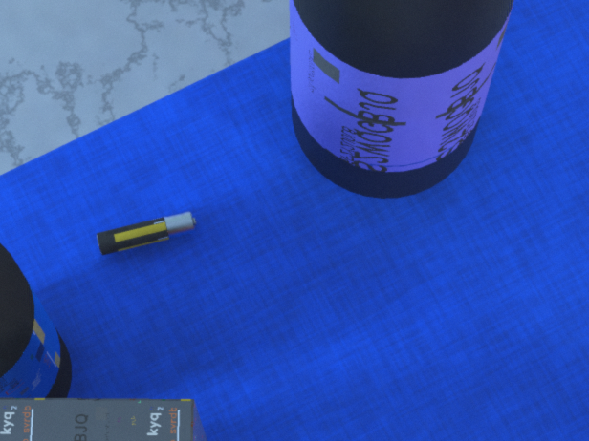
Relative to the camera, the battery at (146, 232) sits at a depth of 798 millimeters.
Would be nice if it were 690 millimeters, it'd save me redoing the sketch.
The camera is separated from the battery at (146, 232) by 798 millimeters.
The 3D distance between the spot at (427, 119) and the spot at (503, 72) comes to 128 millimeters.
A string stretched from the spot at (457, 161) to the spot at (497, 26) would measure 155 millimeters.
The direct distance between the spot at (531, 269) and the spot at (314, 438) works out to 126 millimeters.
